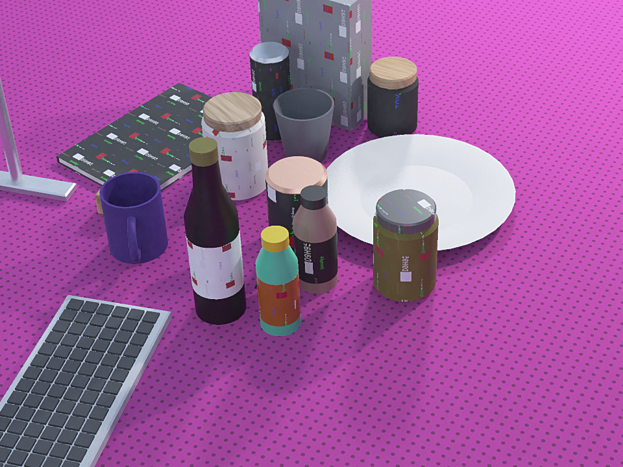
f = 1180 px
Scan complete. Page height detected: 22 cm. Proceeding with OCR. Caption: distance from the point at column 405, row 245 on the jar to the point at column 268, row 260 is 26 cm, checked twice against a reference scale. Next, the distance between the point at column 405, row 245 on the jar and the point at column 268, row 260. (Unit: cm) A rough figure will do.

You said it's 26 cm.

